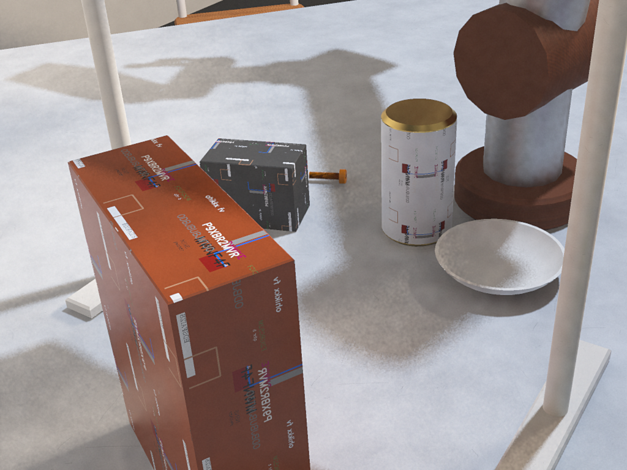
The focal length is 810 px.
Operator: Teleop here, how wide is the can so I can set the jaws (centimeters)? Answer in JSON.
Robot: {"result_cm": 6.4}
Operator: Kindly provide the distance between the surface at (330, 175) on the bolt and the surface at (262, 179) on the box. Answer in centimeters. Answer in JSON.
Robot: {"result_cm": 11.8}
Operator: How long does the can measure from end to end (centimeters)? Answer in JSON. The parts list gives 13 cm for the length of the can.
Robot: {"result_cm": 13}
